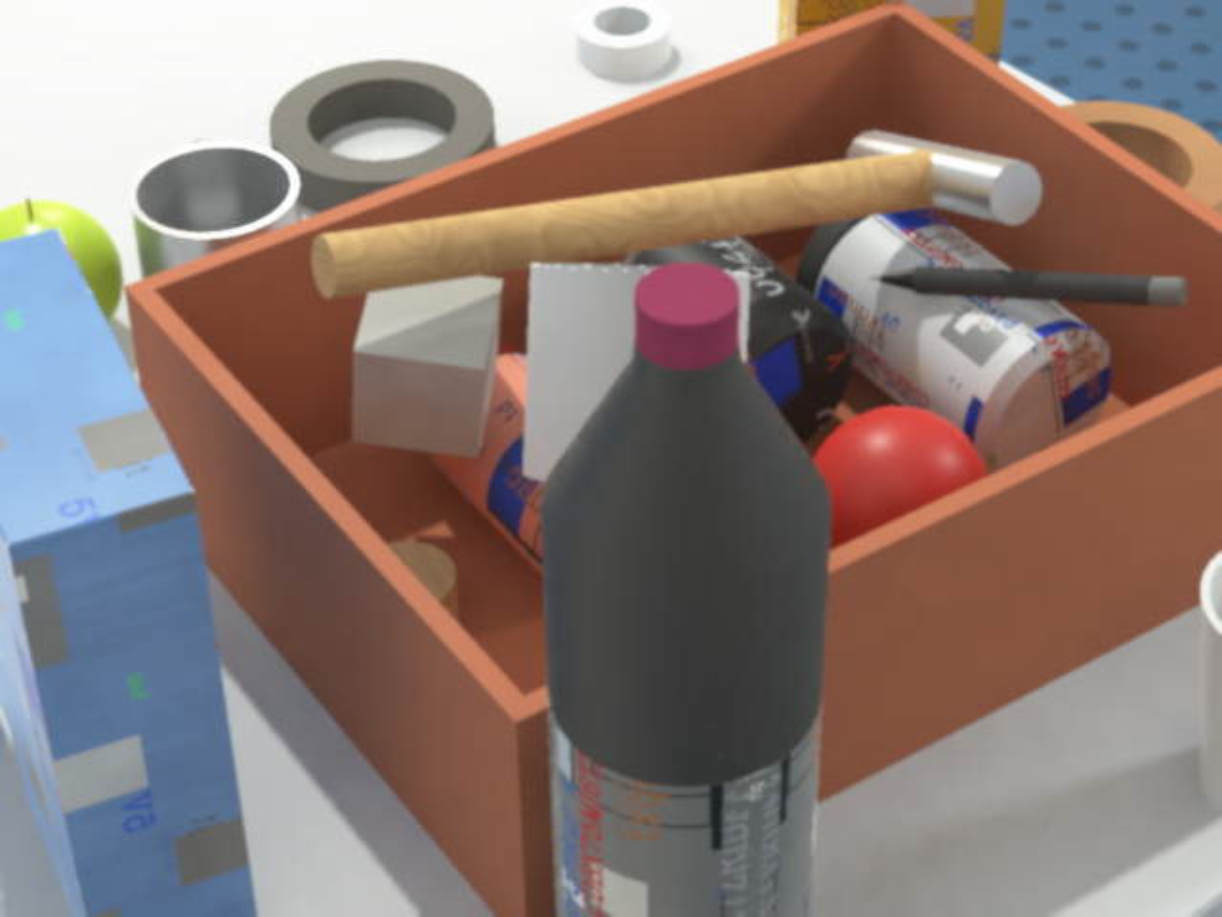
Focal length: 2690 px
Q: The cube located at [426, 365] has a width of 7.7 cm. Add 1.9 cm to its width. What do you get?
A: 9.6 cm
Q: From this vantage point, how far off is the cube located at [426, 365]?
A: about 138.8 cm
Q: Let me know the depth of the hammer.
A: about 143.7 cm
